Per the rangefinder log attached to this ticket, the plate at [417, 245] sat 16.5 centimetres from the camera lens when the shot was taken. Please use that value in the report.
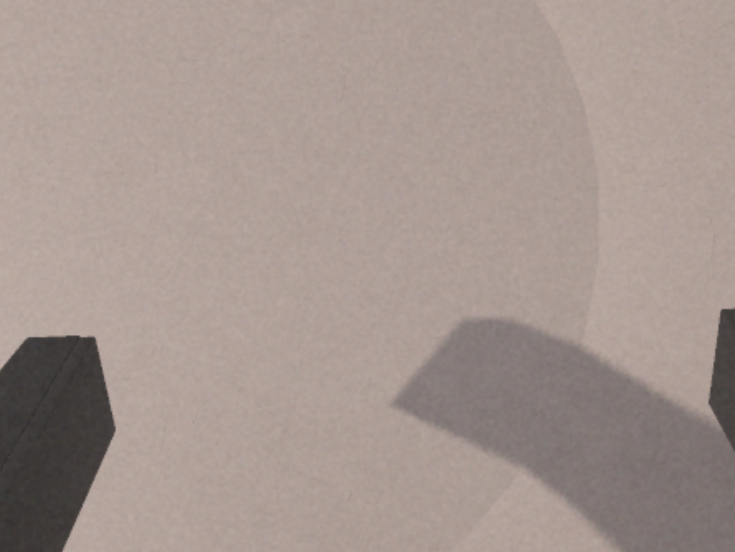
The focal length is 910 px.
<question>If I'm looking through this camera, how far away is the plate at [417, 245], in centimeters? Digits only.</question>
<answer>16.5</answer>
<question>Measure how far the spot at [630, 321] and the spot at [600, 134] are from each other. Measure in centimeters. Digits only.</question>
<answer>3.4</answer>
